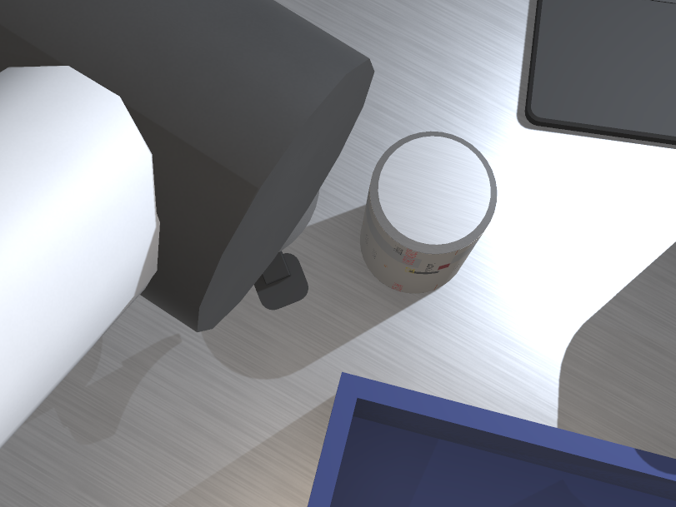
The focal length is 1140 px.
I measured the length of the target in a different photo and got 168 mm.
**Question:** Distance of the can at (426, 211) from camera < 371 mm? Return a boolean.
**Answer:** False

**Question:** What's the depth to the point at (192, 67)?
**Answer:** 319 mm.

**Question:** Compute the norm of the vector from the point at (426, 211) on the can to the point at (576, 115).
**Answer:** 178 mm.

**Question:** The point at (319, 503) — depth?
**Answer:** 553 mm.

